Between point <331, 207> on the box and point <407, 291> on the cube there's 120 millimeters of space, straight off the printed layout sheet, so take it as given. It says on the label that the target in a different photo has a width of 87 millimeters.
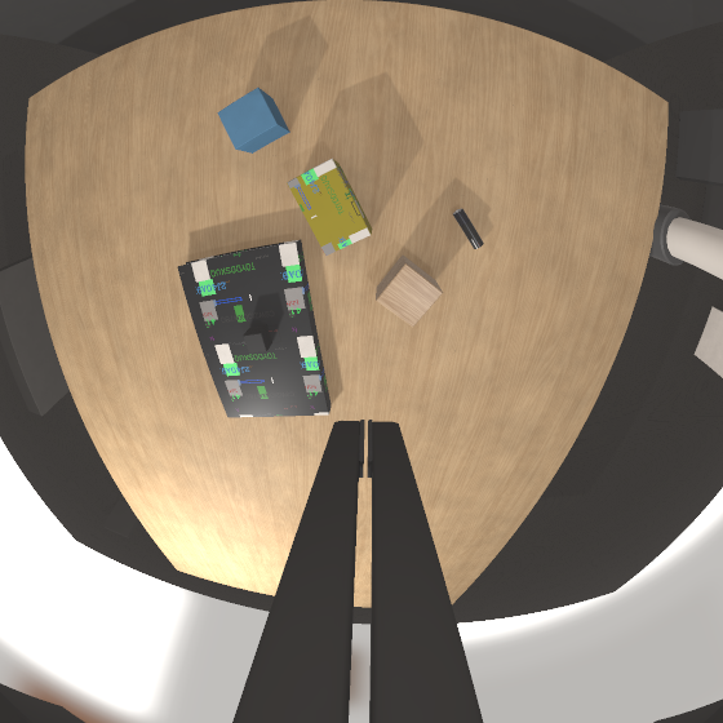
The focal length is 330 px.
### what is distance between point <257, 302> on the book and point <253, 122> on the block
roughly 217 millimeters

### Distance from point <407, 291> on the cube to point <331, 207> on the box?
120 millimeters

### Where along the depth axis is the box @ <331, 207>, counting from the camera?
roughly 301 millimeters

